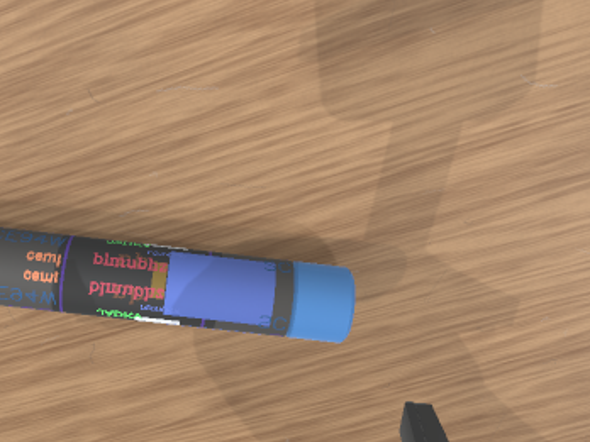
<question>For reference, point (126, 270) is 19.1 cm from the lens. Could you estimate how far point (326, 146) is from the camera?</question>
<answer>19.4 cm</answer>
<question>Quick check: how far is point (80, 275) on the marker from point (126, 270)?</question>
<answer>1.3 cm</answer>
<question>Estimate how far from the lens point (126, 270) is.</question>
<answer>19.1 cm</answer>
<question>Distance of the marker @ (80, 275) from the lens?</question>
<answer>18.8 cm</answer>
